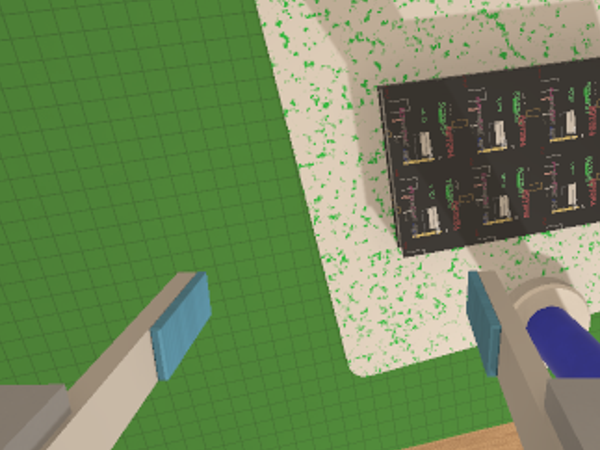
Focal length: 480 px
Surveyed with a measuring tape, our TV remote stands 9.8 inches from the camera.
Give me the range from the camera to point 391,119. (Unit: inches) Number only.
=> 14.4
